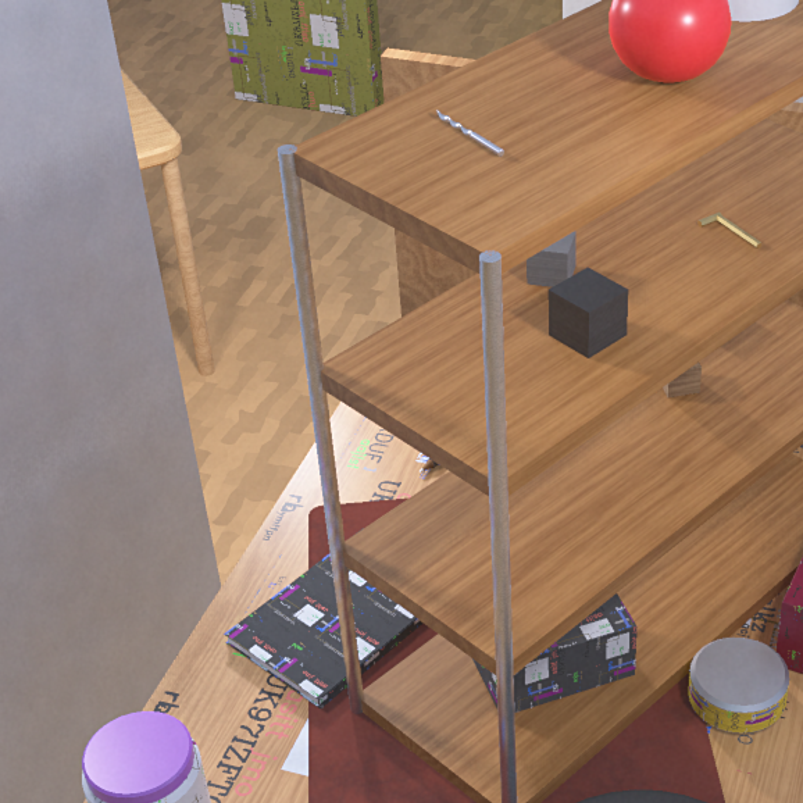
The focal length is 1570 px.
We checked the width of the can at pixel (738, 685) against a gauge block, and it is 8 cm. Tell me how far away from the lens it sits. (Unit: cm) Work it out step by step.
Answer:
True span = 8.0 cm (given)
Edge pixels: (689, 685), (788, 685)
Span in the image = 788 − 689 = 99 px
Depth = focal length × true span / span in the image = 1570 × 8.0 / 99 = 126.9 cm
